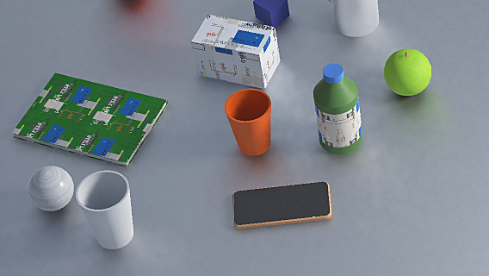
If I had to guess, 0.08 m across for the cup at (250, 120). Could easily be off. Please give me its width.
Around 0.06 m across.

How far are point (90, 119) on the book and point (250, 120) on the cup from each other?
Around 0.26 m, point to point.

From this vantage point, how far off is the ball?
Depth: 2.24 m.

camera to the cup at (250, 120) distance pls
2.36 m from the camera.

